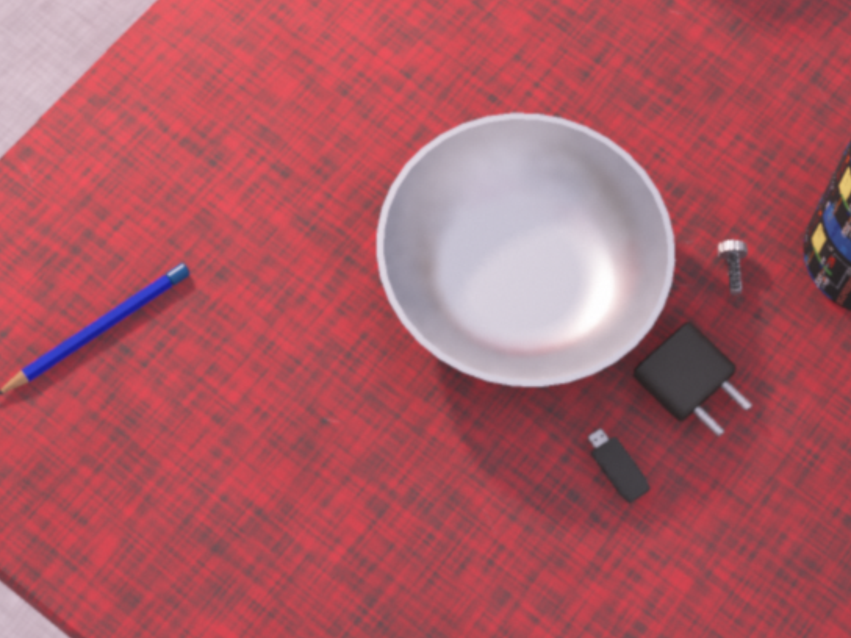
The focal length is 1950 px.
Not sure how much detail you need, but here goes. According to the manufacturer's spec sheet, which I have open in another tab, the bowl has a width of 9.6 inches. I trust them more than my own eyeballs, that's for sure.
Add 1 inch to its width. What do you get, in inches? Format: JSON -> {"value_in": 10.6}
